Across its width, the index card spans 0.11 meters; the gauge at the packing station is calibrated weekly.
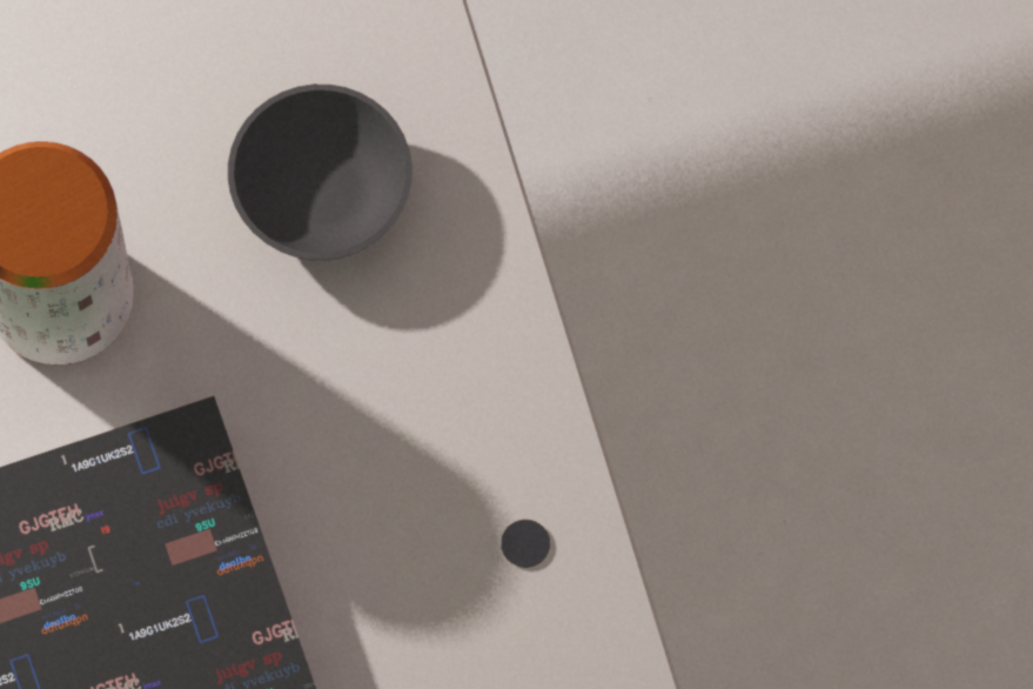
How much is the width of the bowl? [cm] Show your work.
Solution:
Depth ≈ 244.7 cm
Opposite edges: (242, 125), (398, 218)
Apparent span = √((398 − 242)² + (218 − 125)²) = 182 px
Focal length ≈ 5510 px
True span = depth × apparent span ÷ focal length = 244.7 × 182 ÷ 5510 = 8.1 cm
